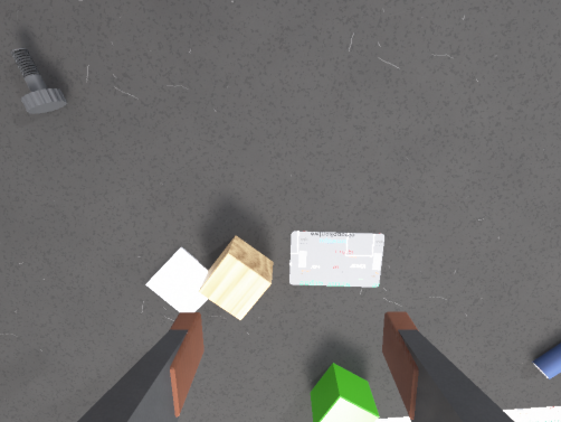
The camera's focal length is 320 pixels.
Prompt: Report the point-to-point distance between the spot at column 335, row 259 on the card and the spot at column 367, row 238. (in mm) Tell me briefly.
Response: Roughly 34 mm.

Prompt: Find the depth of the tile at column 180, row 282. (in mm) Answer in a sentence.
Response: It's roughly 310 mm from the lens.

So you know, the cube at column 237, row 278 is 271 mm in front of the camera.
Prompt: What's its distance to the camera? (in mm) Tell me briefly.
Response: According to the information above, 271 mm.

